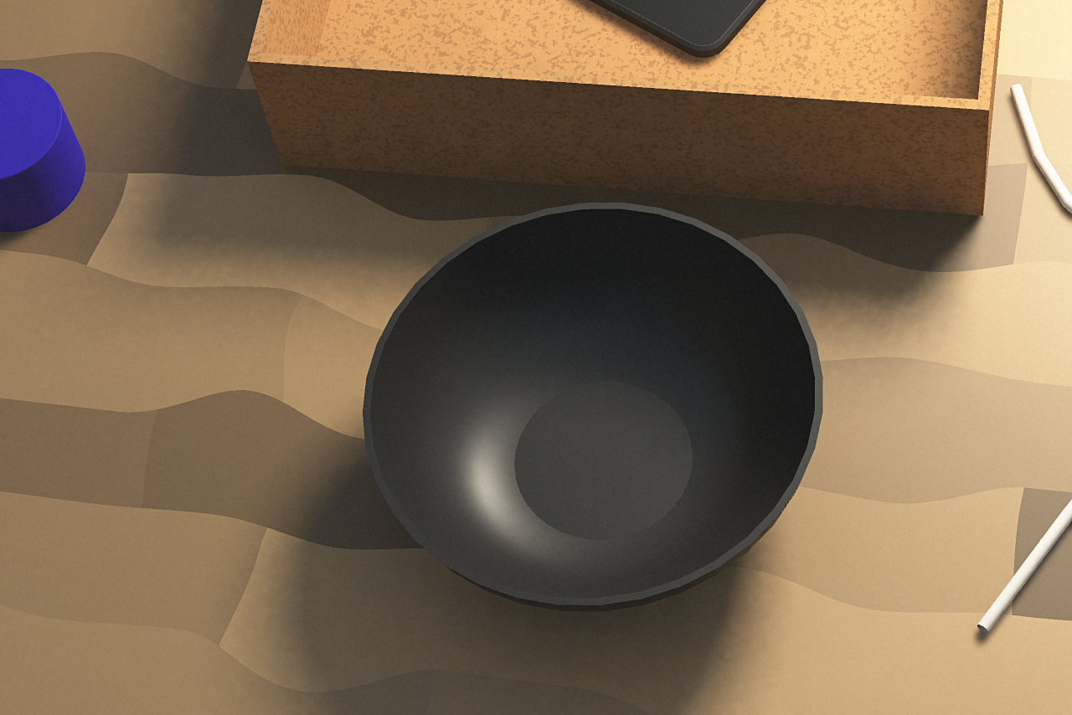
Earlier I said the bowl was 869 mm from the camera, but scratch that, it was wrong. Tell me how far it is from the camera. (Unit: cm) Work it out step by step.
Physical size ≈ 17.5 cm
Edge pixels: (363, 406), (822, 406)
Apparent size = 822 - 363 = 459 px
Focal length ≈ 2710 px
Depth = focal length × physical size / apparent size = 2710 × 17.5 / 459 = 103.3 cm
